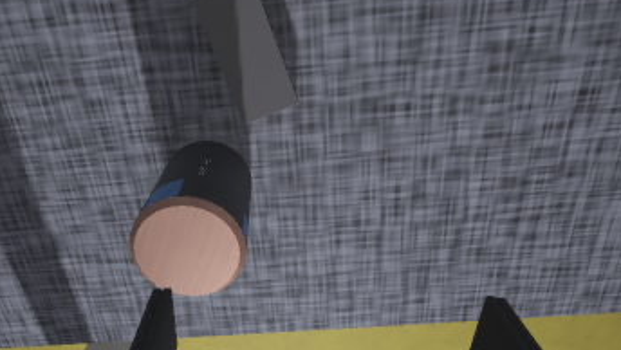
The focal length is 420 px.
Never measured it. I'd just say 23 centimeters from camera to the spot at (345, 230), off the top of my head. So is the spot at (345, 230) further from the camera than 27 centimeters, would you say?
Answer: yes
